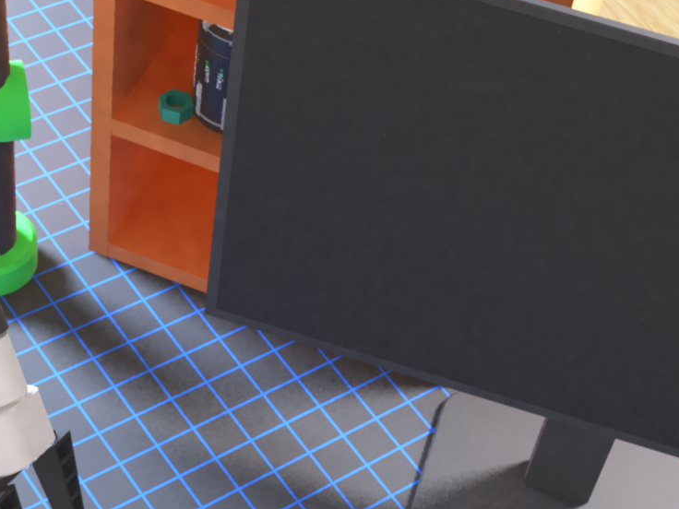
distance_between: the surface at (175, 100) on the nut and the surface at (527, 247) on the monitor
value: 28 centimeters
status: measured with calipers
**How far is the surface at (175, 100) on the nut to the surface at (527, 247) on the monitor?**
28 centimeters

